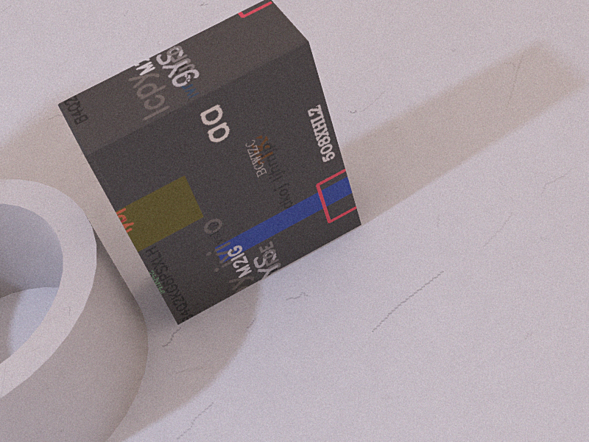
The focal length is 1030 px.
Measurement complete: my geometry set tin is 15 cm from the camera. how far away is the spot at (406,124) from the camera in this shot Approximately 39.7 cm.
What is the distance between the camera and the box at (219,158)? Approximately 31.9 cm.
